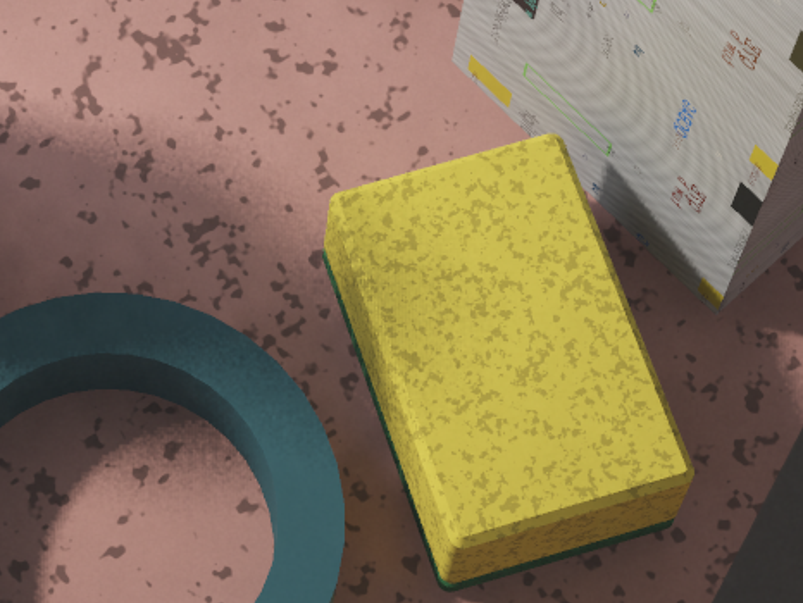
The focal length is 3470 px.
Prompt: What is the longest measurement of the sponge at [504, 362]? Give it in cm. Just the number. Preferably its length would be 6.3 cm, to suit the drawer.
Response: 9.3

